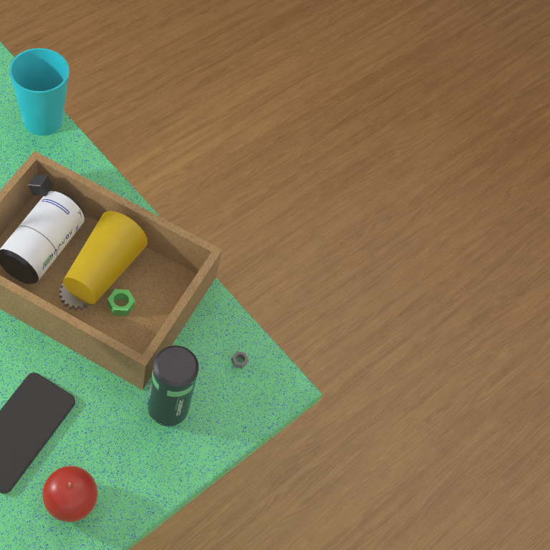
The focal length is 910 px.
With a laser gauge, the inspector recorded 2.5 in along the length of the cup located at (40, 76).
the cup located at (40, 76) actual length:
2.5 in
